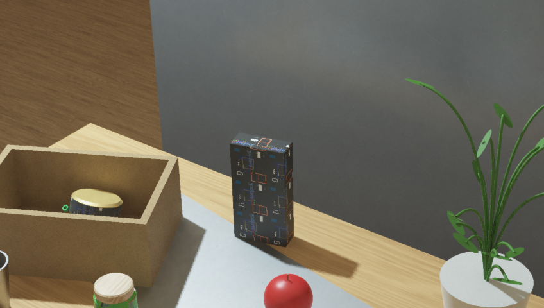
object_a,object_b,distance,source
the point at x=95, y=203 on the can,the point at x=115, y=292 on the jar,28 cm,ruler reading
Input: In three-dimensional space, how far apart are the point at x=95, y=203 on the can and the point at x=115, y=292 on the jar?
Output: 28 cm
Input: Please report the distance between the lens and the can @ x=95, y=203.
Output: 179 cm
